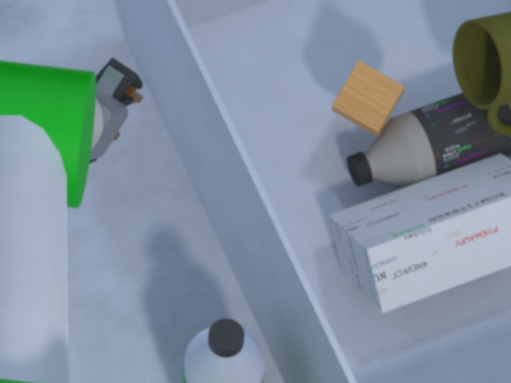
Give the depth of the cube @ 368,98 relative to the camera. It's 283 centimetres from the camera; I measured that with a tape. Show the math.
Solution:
Distance ≈ 283.0 cm, as given
So the depth is 283.0 cm.
